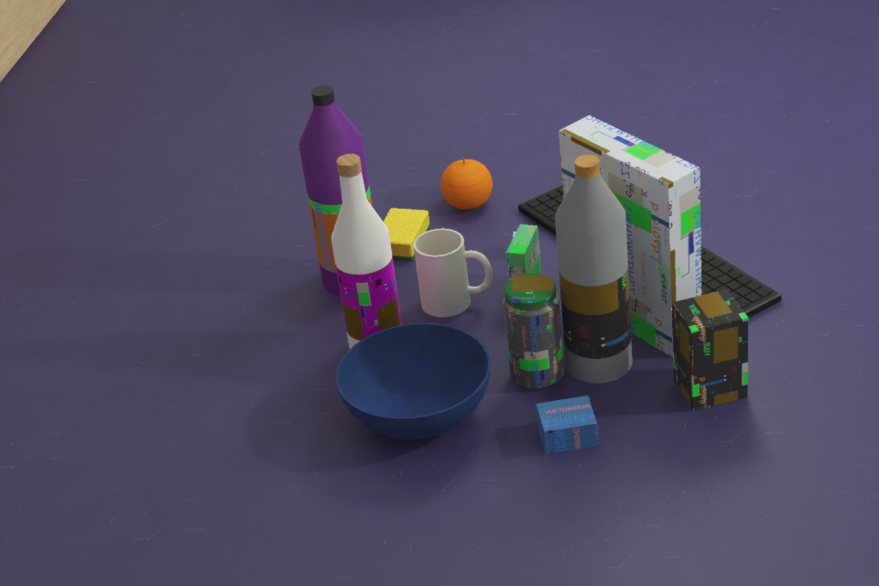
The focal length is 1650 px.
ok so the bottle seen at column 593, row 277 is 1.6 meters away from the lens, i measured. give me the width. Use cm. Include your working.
Depth ≈ 160.0 cm (given)
Endpoints: (559, 270), (627, 267)
Apparent span = √((627 - 559)² + (270 - 267)²) = 68 px
Actual span = depth × apparent span / focal length = 160.0 × 68 / 1650 = 6.6 cm
